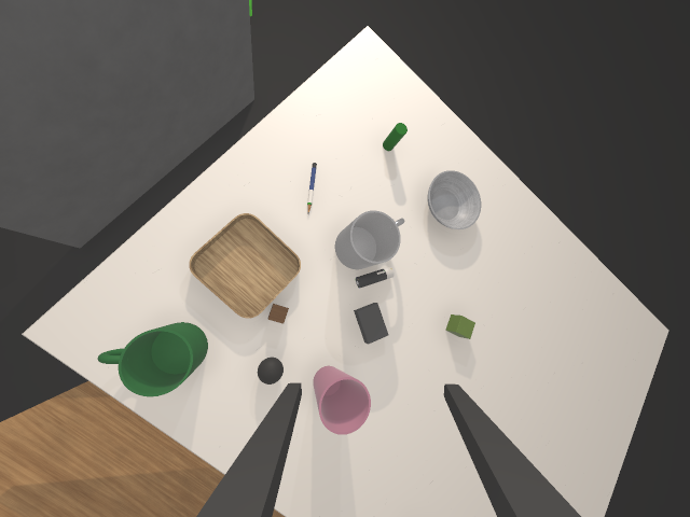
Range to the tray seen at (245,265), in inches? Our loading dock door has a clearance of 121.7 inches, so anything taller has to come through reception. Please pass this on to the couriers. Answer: 18.3 inches.
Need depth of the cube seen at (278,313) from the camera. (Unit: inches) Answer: 17.6 inches.
